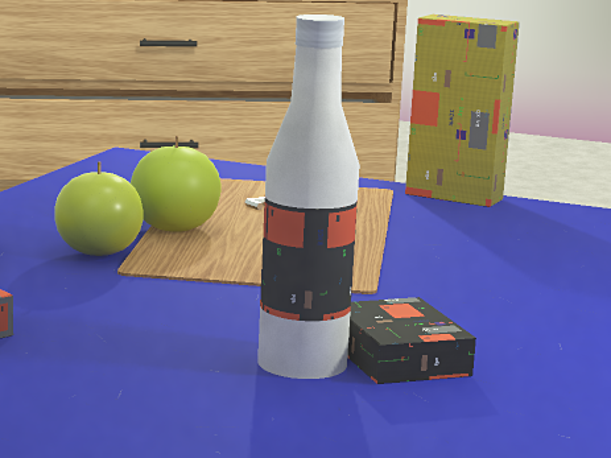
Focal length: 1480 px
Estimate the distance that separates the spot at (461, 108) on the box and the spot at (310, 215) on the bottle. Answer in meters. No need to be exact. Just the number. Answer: 0.52
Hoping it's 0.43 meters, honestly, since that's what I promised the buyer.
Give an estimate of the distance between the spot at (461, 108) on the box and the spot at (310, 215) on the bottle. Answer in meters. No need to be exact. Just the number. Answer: 0.52
